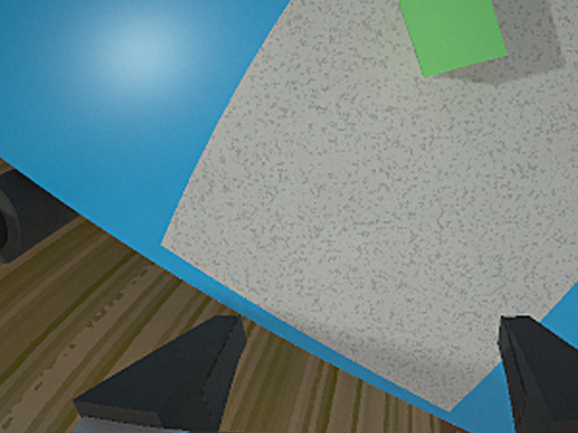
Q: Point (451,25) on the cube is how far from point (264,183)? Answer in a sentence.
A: The distance from point (451,25) on the cube to point (264,183) is 0.186 meters.
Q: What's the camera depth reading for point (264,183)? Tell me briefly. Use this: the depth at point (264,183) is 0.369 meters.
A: The distance between the lens and point (264,183) is 0.369 meters.
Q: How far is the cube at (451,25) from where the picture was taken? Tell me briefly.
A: The cube at (451,25) is at a depth of 0.249 meters.
